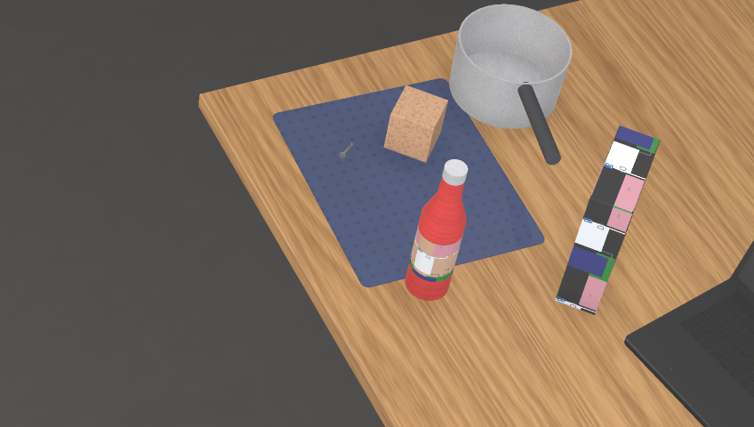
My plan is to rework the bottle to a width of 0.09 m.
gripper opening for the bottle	0.06 m.
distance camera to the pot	2.82 m.
